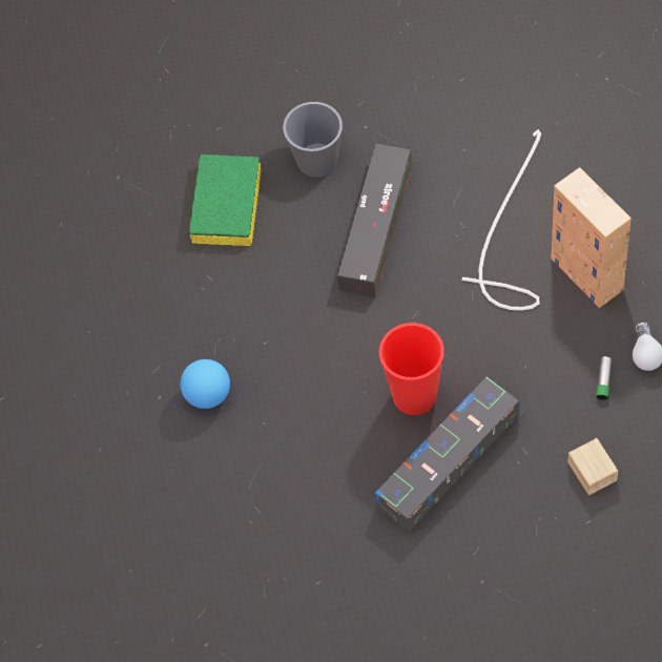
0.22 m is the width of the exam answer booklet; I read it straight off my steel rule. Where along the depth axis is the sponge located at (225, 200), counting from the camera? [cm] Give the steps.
Real size ≈ 7.6 cm
Endpoints: (194, 196), (256, 204)
Apparent size = √((256 − 194)² + (204 − 196)²) = 63 px
Focal length ≈ 2150 px
Depth = focal length × real size ÷ apparent size = 2150 × 7.6 ÷ 63 = 259.4 cm
